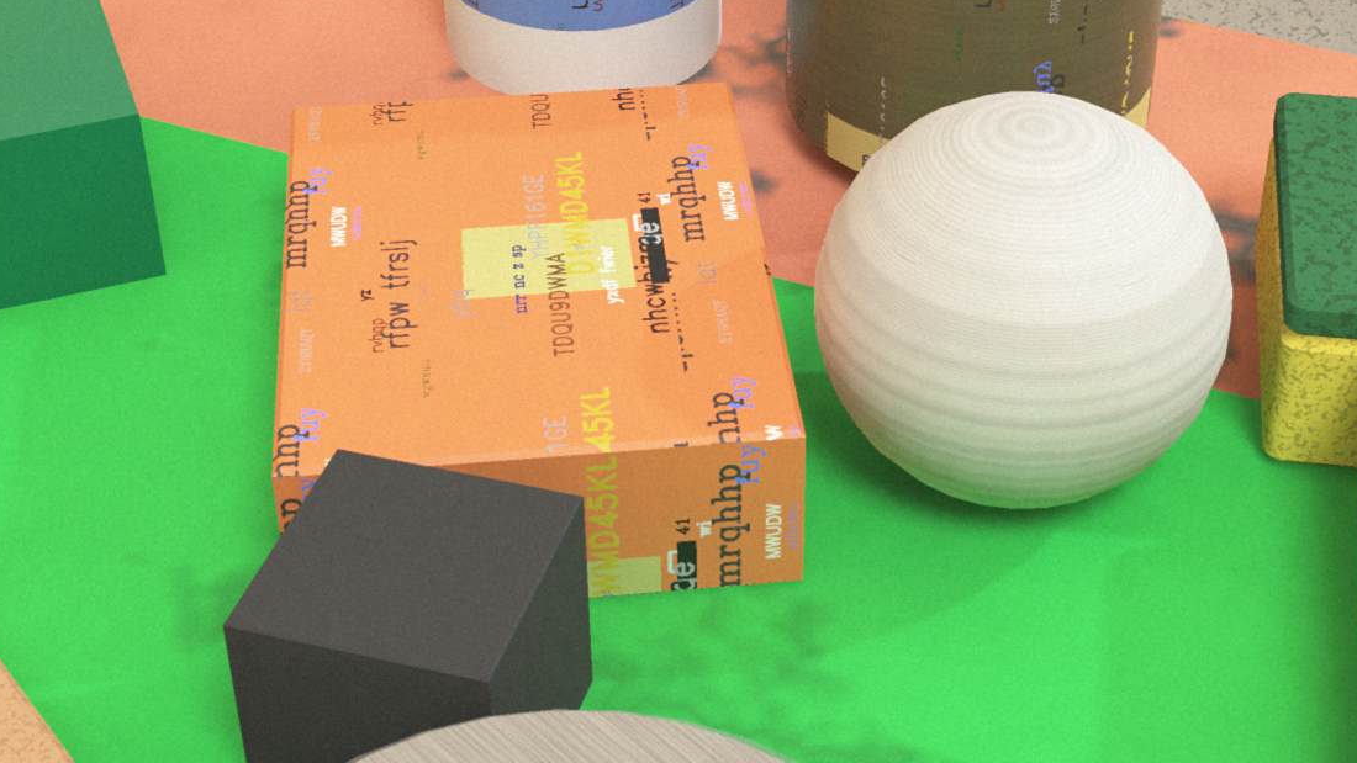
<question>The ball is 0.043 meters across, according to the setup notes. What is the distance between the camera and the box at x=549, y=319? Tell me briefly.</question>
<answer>The camera is 0.264 meters from the box at x=549, y=319.</answer>
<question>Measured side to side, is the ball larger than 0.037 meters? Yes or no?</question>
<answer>yes</answer>
